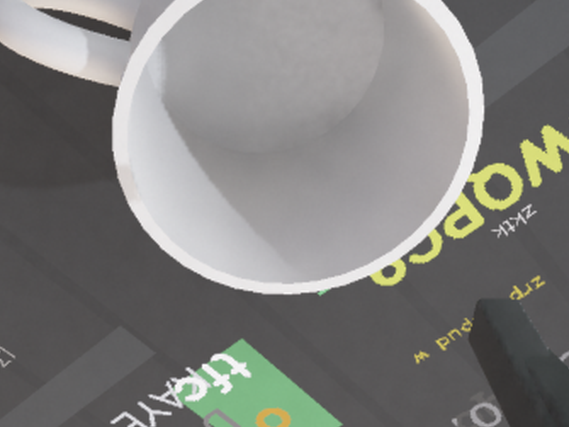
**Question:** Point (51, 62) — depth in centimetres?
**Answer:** 14.5cm

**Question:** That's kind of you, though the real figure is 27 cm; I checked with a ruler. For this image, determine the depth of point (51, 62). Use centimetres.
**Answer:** 27cm

